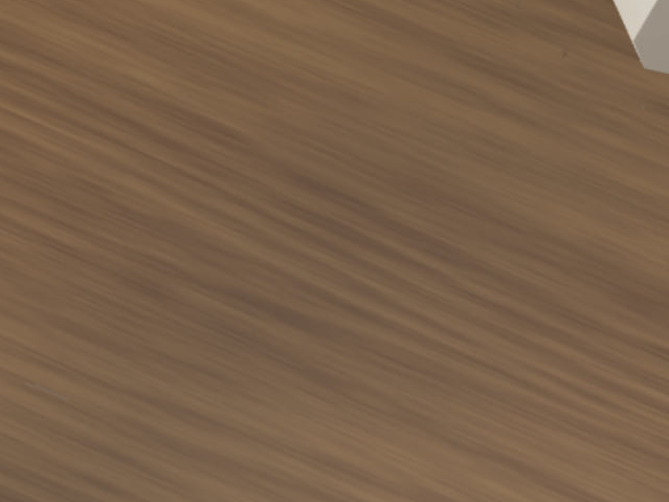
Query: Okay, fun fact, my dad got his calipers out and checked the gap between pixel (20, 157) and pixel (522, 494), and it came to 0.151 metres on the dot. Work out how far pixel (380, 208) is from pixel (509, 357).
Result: 0.05 metres
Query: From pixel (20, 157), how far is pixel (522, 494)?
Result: 0.151 metres
